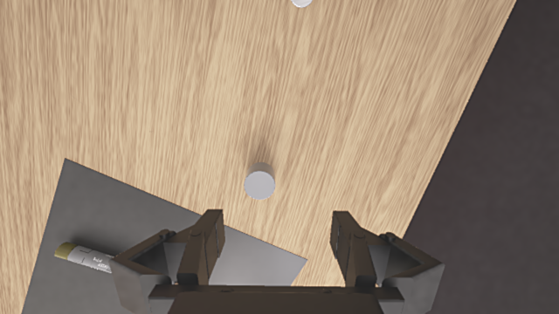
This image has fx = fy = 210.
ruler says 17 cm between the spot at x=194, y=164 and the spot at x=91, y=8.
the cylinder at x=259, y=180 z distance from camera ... 21.5 cm
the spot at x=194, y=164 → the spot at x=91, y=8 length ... 17 cm
